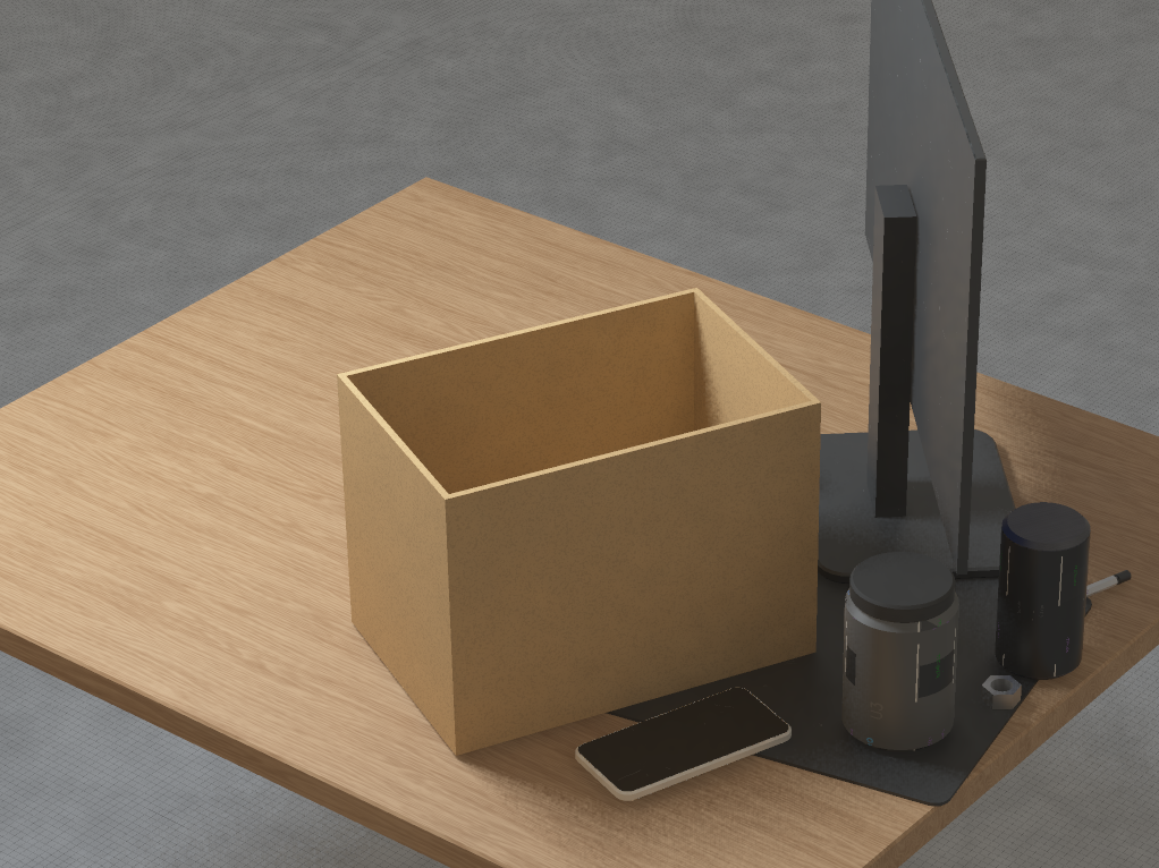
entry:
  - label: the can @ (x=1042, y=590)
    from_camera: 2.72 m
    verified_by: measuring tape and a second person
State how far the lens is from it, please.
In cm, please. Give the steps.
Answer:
Depth ≈ 272.0 cm (your figure)
No estimate is needed, so the answer is 272.0 cm.
